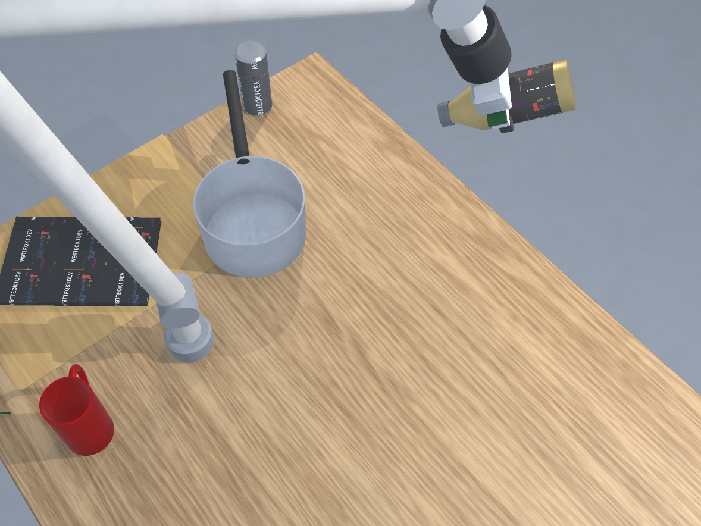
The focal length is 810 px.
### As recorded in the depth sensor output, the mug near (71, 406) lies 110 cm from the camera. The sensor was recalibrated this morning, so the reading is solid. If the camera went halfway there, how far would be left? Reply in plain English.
Going by the figure you gave, it's 55 cm.

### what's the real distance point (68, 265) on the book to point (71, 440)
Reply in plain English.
It comes to 31.2 cm.

